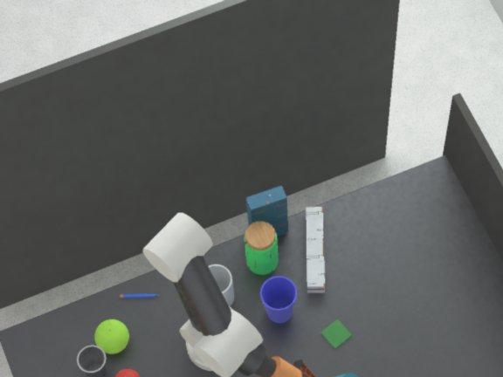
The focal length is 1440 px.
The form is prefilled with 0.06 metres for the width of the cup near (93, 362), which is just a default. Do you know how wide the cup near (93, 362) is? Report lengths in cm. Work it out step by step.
Depth ≈ 327.7 cm
Endpoints: (81, 350), (105, 374)
Size in pixels = √((105 - 81)² + (374 - 350)²) = 34 px
Actual size = depth × size in pixels / focal length = 327.7 × 34 / 1440 = 7.7 cm
